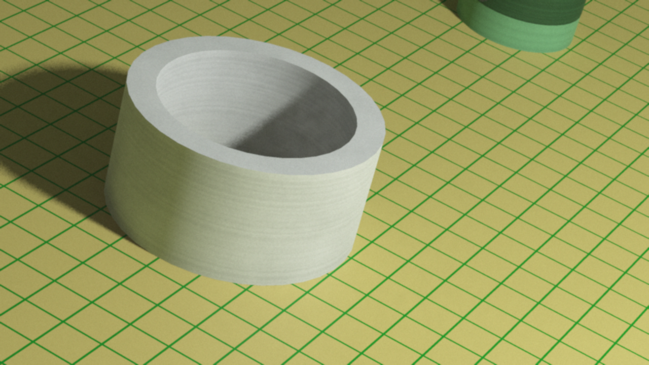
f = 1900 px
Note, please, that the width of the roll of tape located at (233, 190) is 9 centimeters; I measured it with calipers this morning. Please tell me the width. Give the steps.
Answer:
Actual span = 9.0 cm (given)
There's nothing to calculate: the width is 9.0 cm.
